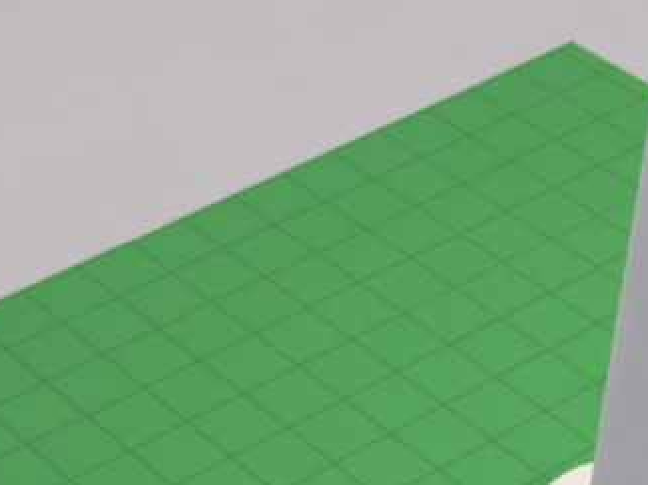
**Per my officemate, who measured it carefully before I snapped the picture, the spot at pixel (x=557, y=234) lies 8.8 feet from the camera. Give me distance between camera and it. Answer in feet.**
8.8

